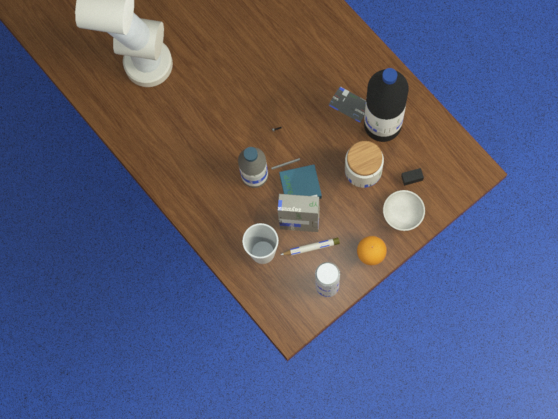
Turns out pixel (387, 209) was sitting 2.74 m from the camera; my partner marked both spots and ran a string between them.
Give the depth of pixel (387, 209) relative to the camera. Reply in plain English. Depth: 2.74 m.
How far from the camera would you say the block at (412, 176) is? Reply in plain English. That's 2.74 m.
